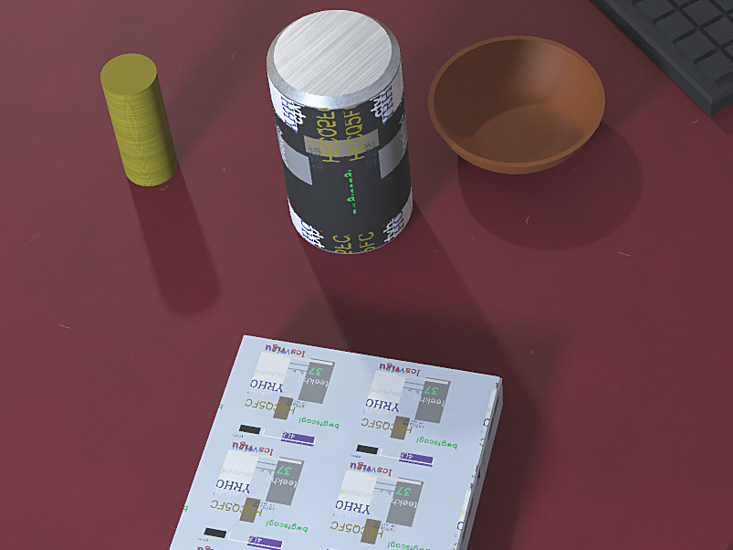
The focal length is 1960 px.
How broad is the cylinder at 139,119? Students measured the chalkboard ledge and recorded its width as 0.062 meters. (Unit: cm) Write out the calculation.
Distance ~ 103.4 cm
Opposite edges: (113, 126), (165, 113)
Apparent span = sqrt((165 - 113)**2 + (126 - 113)**2) = 54 px
Real span = distance * apparent span / focal length = 103.4 * 54 / 1960 = 2.8 cm
